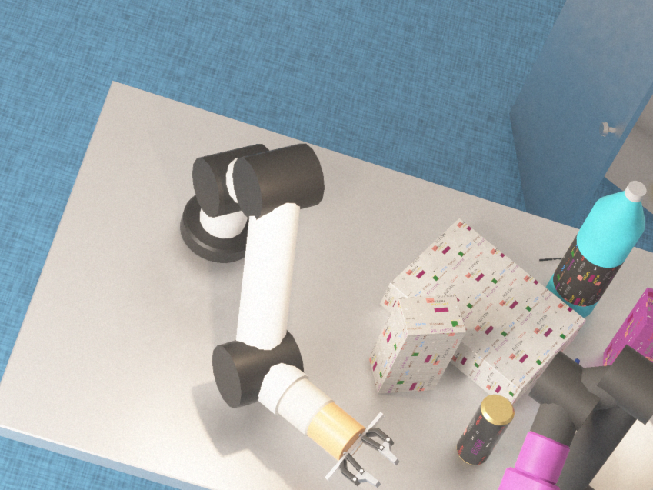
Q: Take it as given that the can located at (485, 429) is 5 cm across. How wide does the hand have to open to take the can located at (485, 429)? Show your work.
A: Physical size = 5.0 cm (from the question)
There's nothing to calculate: the width is 5.0 cm.
